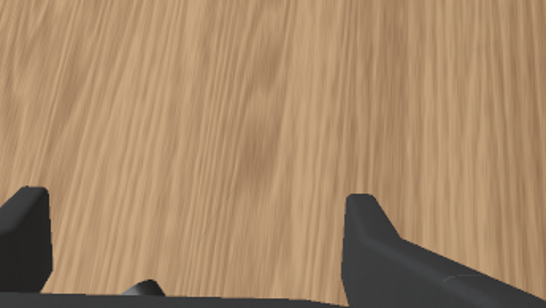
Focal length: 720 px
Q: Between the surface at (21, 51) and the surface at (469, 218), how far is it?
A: roughly 161 millimetres
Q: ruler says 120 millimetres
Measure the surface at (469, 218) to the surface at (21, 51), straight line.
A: I'll go with the given 120 millimetres.
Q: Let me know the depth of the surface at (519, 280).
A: That's 136 millimetres.
